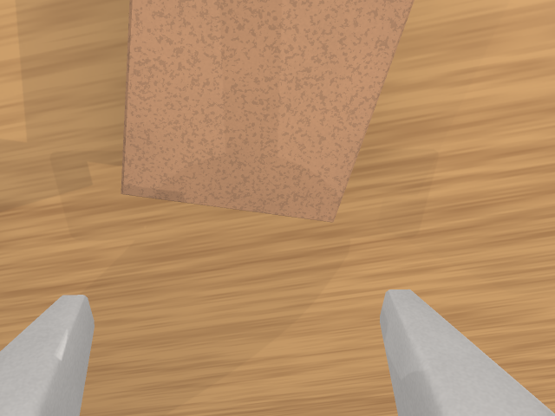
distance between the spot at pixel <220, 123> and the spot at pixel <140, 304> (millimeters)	115
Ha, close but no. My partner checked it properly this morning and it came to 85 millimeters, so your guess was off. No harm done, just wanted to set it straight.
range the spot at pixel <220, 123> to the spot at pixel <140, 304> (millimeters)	85
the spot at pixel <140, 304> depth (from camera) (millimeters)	173
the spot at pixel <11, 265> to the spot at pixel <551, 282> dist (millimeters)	168
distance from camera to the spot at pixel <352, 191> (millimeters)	149
